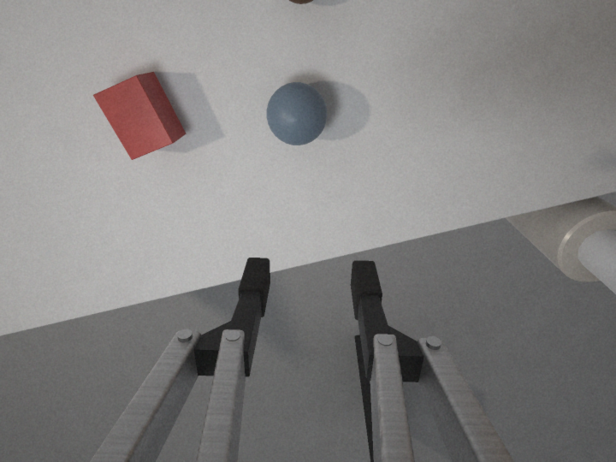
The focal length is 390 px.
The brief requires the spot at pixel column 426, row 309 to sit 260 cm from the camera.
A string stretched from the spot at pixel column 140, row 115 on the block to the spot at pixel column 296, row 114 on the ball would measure 14.3 cm.
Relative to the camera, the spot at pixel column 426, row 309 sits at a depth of 165.2 cm.
